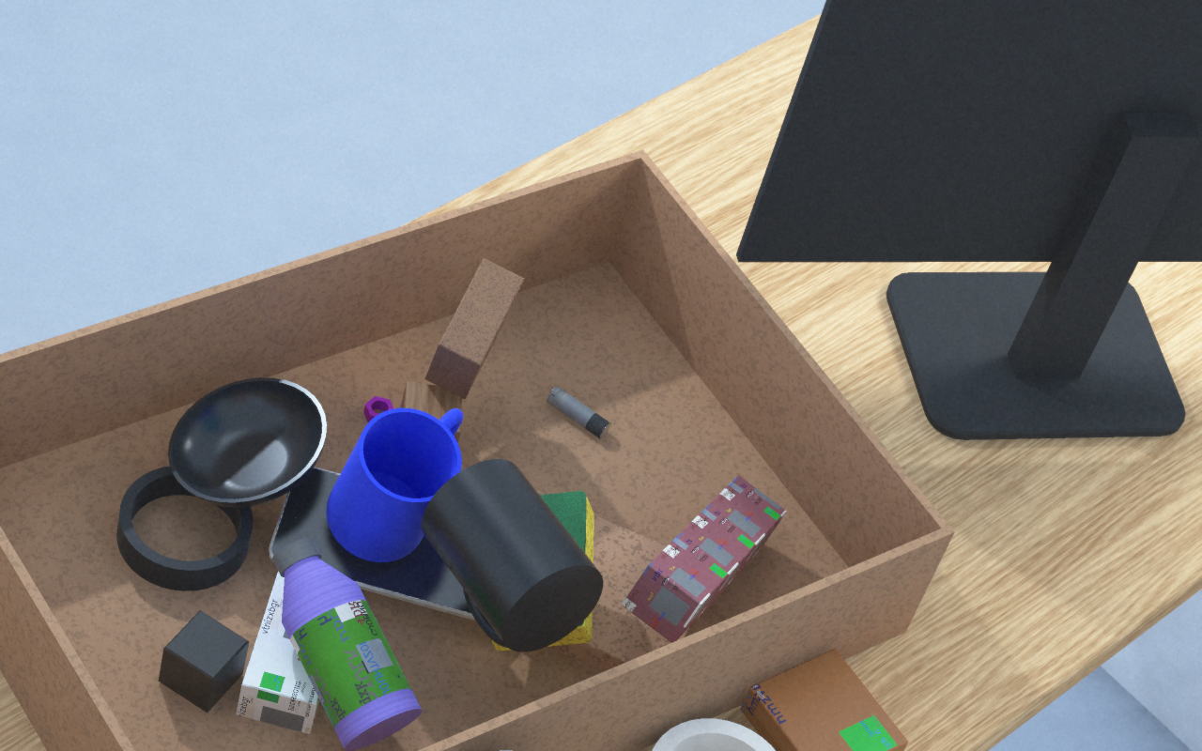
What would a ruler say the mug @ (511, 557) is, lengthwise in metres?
0.13 metres
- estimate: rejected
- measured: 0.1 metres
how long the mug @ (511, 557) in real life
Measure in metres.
0.1 metres
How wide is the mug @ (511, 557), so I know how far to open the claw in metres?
0.06 metres
